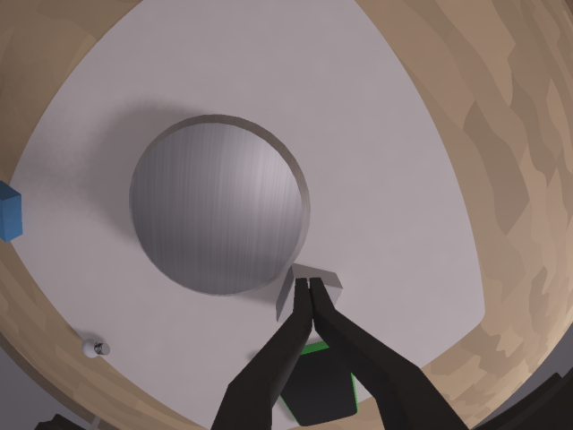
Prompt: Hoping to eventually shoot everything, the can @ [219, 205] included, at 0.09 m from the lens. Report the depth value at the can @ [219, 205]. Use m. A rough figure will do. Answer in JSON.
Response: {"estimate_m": 0.1}

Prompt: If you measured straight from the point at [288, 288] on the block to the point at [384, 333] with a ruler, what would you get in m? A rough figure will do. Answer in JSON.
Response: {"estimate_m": 0.1}

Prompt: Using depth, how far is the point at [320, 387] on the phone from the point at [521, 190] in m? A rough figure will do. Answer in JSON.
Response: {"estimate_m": 0.26}

